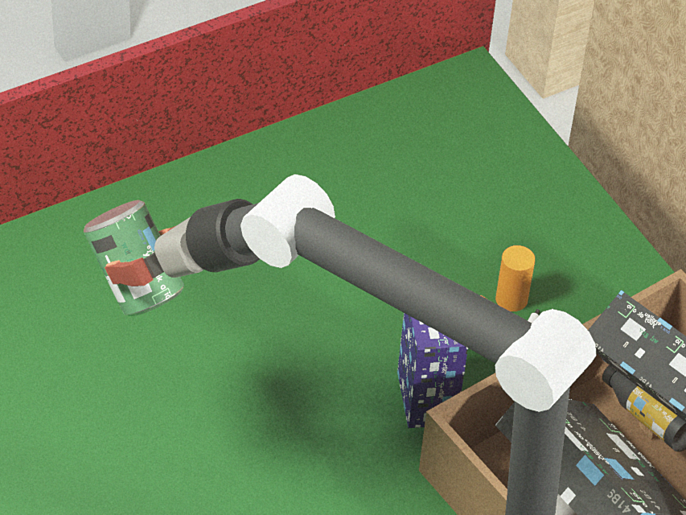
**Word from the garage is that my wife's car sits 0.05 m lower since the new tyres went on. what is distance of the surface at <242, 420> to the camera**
Approximately 2.77 m

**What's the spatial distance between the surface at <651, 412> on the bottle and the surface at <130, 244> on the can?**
Approximately 0.7 m

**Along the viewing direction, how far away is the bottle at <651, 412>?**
Approximately 2.71 m

